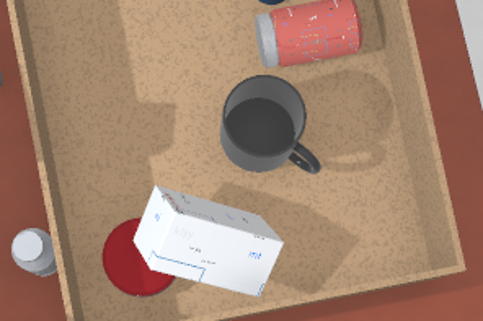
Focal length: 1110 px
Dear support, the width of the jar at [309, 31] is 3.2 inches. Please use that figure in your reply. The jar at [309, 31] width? 3.2 inches wide.
